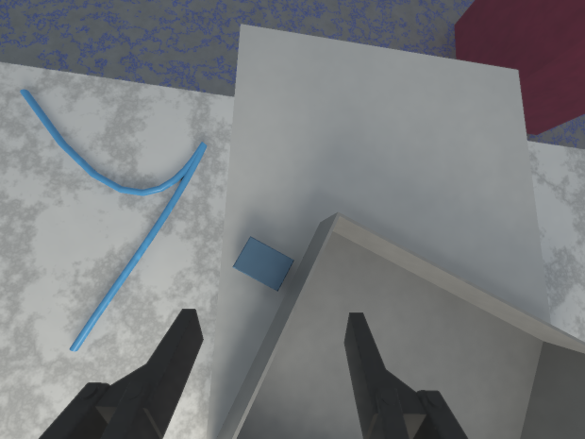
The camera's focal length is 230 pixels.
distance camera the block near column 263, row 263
8.9 in
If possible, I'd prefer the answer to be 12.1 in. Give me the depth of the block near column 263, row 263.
8.9 in
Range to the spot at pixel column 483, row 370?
10.1 in
